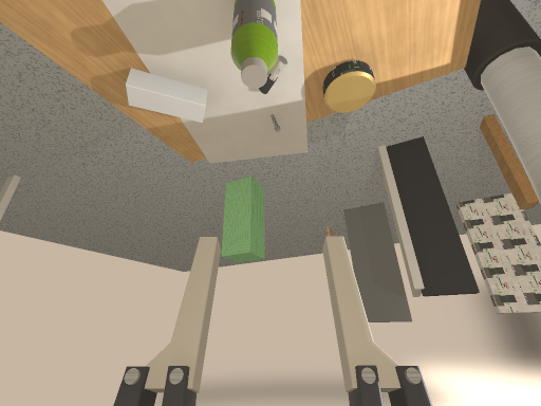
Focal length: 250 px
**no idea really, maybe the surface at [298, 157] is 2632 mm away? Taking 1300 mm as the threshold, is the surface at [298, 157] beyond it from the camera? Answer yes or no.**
yes

